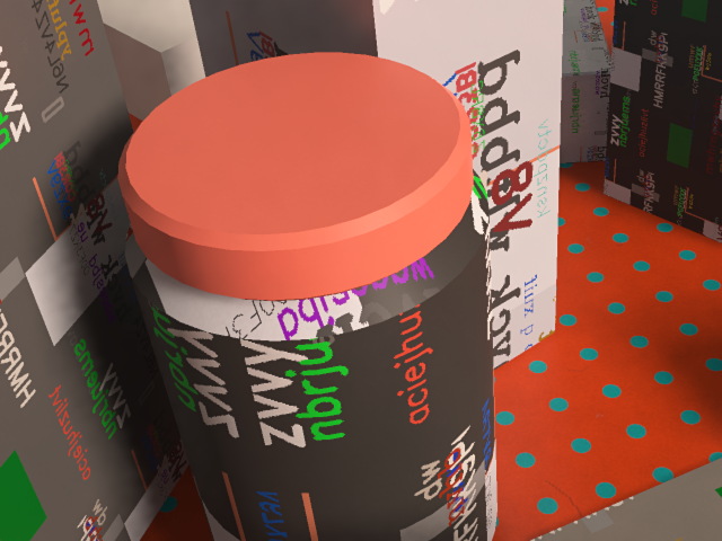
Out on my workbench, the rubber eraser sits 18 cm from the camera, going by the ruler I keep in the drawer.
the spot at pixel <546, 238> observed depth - 29.7 cm
